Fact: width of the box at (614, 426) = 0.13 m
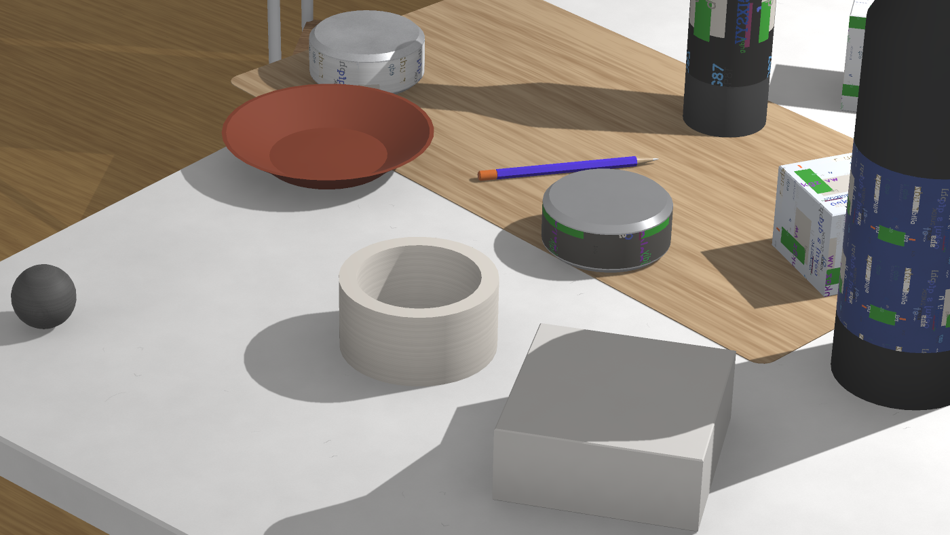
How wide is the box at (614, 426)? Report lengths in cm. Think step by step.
Real span = 13.0 cm (your figure)
Answer: 13.0 cm
